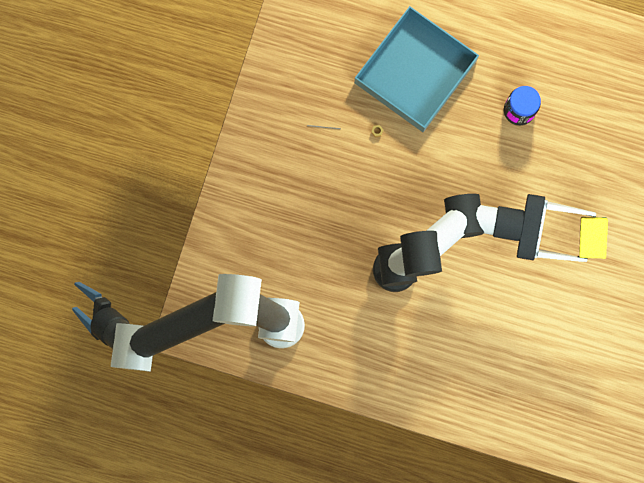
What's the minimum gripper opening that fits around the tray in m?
0.21

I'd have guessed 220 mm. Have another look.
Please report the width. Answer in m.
0.21

